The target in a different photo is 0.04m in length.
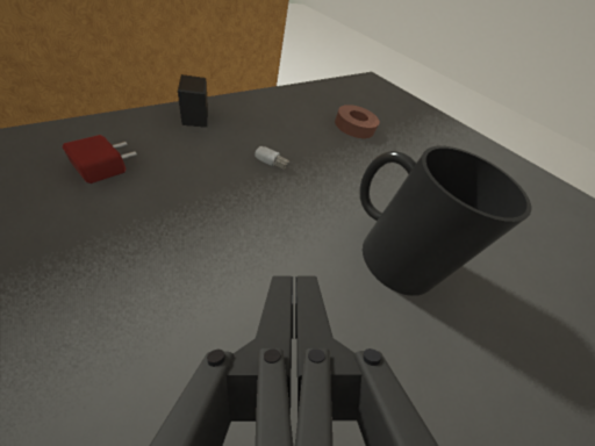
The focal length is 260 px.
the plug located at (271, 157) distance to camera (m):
0.3
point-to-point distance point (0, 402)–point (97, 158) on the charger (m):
0.18
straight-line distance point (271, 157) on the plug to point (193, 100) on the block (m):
0.12
